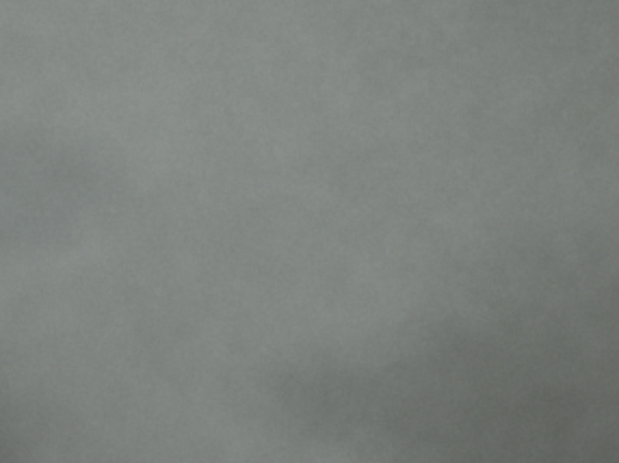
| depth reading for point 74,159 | 16.5 cm |
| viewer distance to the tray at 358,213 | 16.6 cm |
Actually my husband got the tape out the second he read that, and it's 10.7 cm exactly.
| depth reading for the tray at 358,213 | 10.7 cm |
